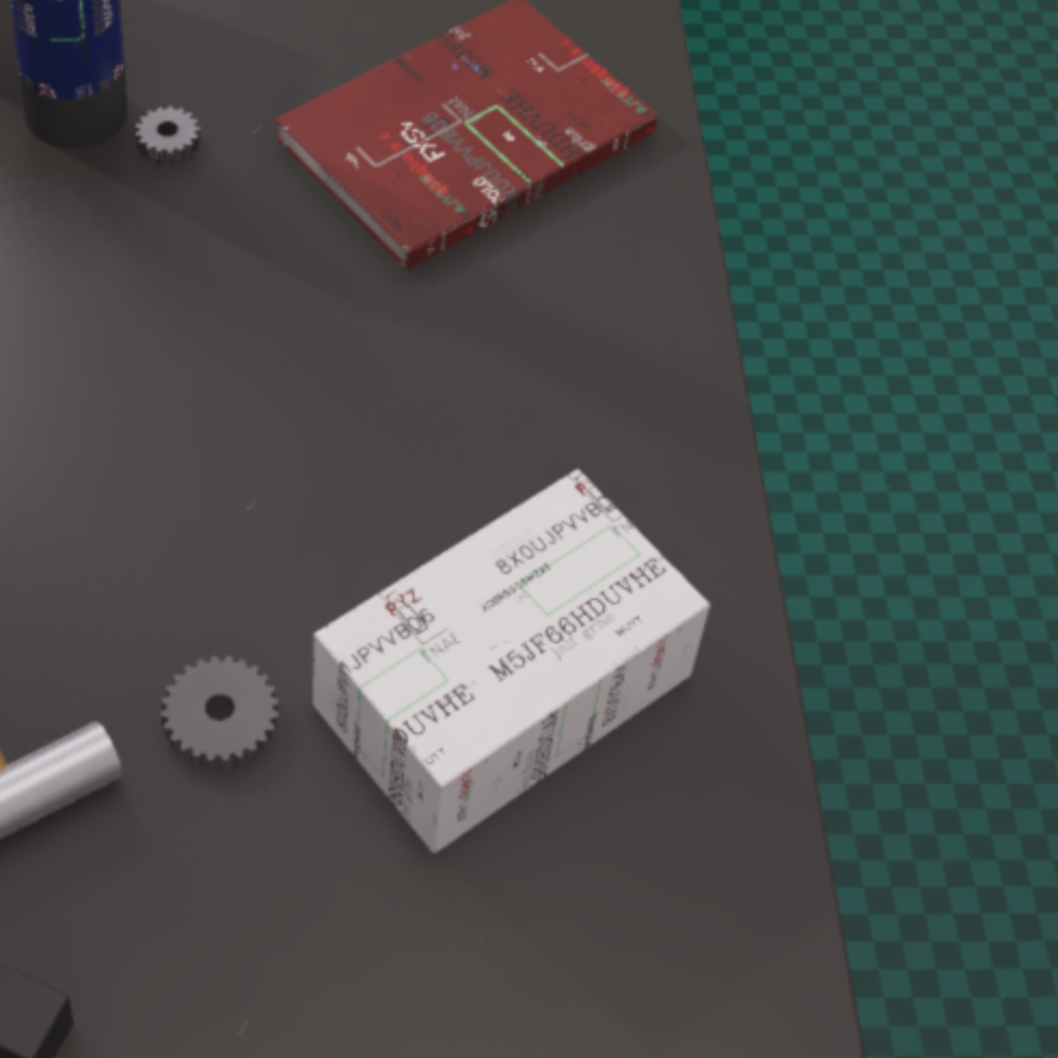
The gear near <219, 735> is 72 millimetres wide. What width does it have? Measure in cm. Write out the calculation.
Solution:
True span ≈ 7.2 cm, as given
There's nothing to calculate: the width is 7.2 cm.
